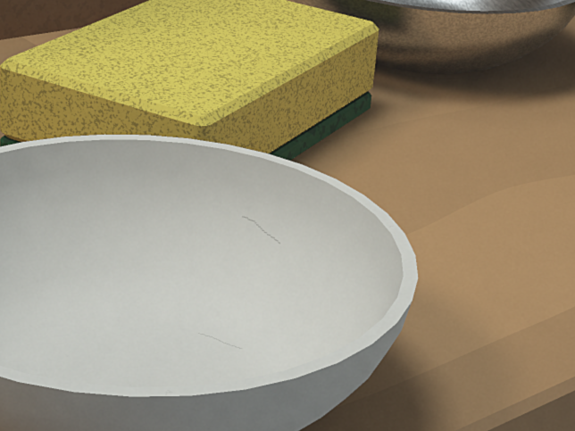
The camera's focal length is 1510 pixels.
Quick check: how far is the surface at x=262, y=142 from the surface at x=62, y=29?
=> About 5.4 inches.
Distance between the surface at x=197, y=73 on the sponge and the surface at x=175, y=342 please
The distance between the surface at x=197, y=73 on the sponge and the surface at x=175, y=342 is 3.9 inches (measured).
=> Based on your figure, 3.9 inches.
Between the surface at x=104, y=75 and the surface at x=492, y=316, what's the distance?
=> I get 4.6 inches.
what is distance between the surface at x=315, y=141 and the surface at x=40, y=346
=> I get 5.4 inches.
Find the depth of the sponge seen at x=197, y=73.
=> The depth is 15.4 inches.
